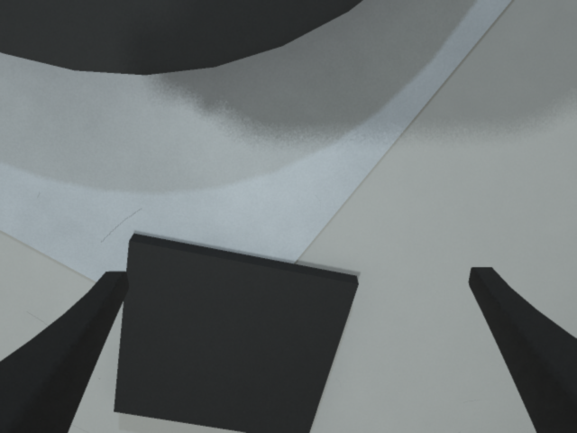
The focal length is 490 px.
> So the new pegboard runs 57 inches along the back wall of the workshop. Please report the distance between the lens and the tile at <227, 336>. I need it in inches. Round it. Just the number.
8
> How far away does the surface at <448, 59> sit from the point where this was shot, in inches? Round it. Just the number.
7
